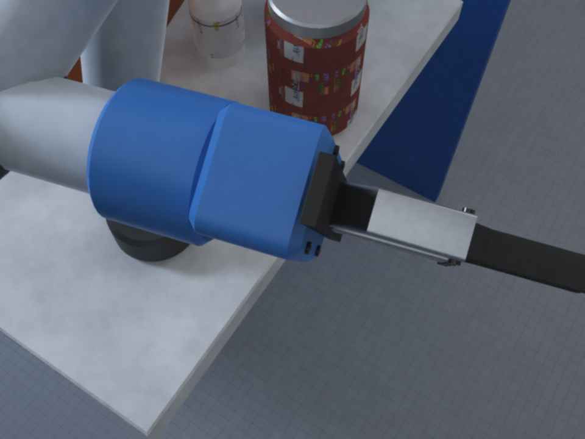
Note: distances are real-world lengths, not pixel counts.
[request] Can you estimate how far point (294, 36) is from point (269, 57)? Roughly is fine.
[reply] The vector from point (269, 57) to point (294, 36) has a length of 5 centimetres.
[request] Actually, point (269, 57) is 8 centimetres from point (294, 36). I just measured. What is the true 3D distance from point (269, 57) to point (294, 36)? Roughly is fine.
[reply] The Euclidean distance from point (269, 57) to point (294, 36) measures 8 centimetres.
